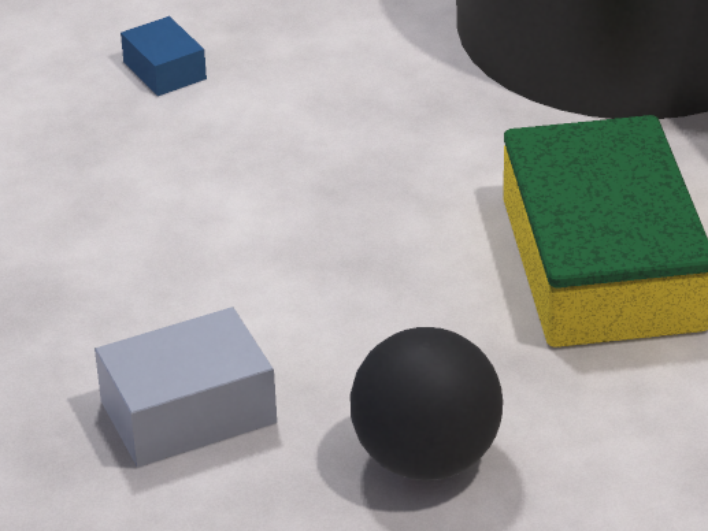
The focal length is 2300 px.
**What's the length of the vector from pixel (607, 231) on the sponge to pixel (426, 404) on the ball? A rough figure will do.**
13 cm

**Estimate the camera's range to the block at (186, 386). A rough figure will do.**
86 cm

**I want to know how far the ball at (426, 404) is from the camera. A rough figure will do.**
82 cm

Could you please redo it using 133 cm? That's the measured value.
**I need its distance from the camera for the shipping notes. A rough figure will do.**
133 cm

